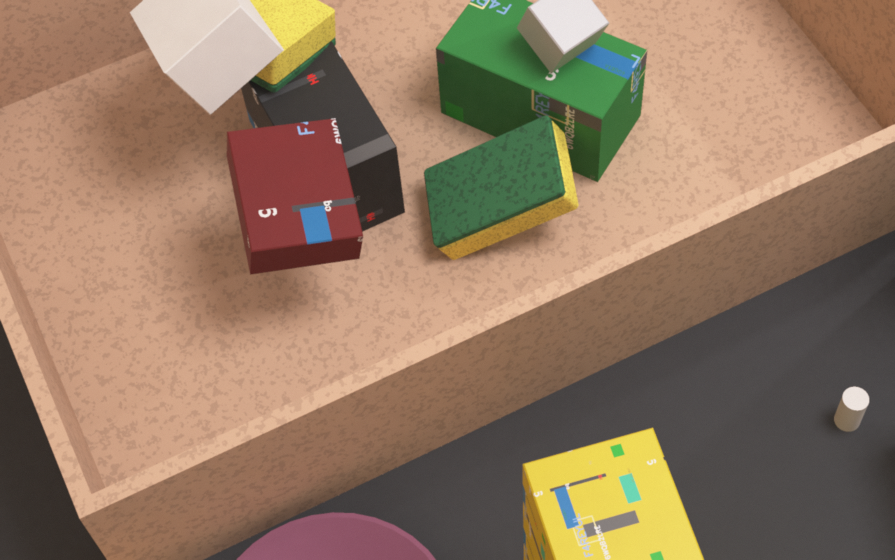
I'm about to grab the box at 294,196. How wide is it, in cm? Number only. 7.1
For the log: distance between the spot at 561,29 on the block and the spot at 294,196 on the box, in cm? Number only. 20.5
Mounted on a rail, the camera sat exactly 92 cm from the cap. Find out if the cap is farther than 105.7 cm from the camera No.
